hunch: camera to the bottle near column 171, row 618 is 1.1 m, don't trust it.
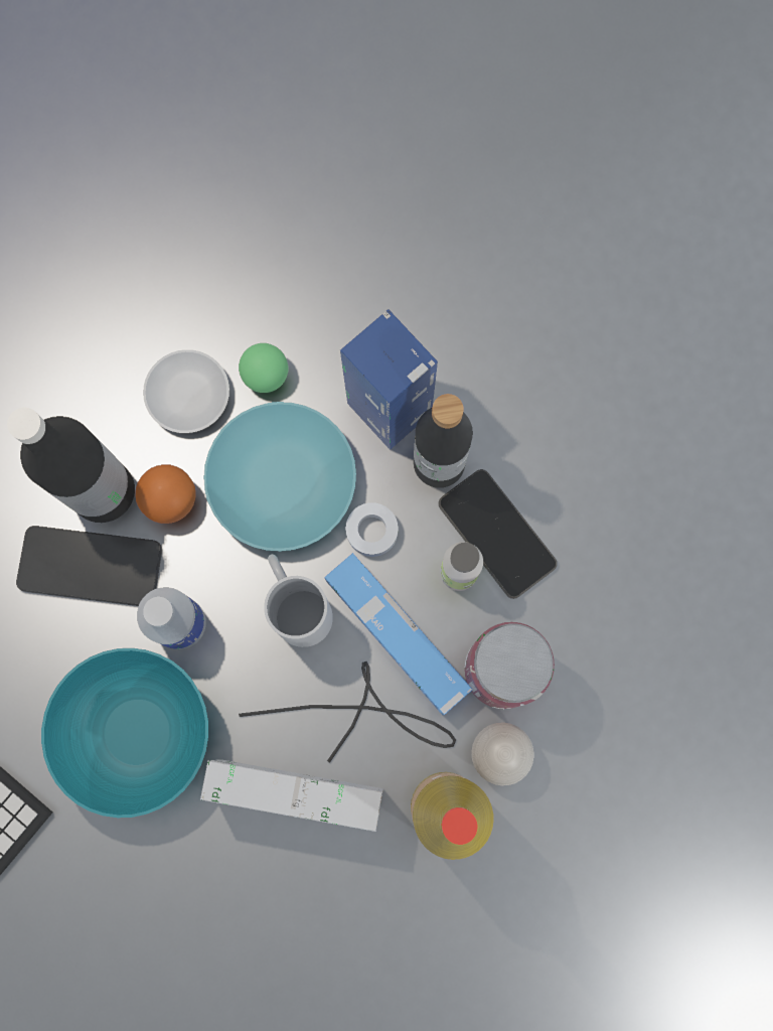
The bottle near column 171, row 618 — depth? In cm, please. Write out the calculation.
Actual span ≈ 5.8 cm
Edges: (155, 642), (187, 595)
Span in the image = √((187 − 155)² + (642 − 595)²) = 57 px
Focal length ≈ 1220 px
Distance from the camera = focal length × actual span / span in the image = 1220 × 5.8 / 57 = 124.1 cm
